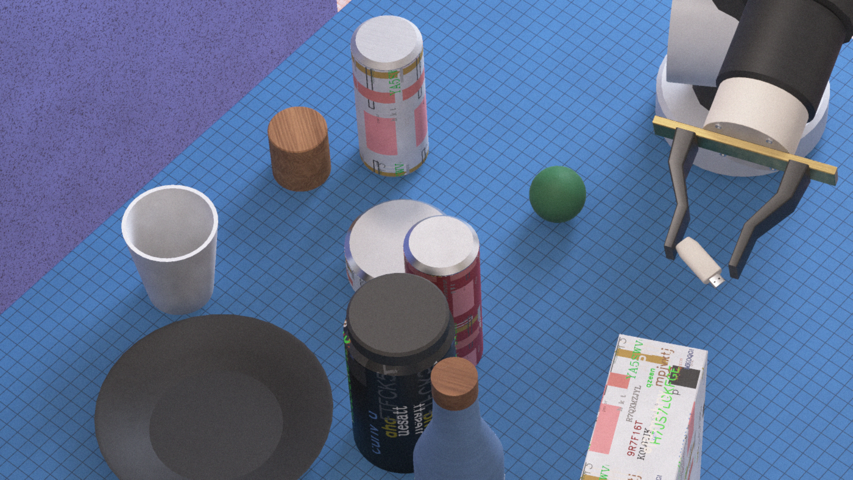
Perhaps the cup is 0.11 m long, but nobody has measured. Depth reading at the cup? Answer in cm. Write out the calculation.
Physical size ≈ 9.7 cm
Edges: (169, 185), (169, 314)
Size in pixels = 314 − 185 = 129 px
Focal length ≈ 3090 px
Depth = focal length × physical size / size in pixels = 3090 × 9.7 / 129 = 232.3 cm
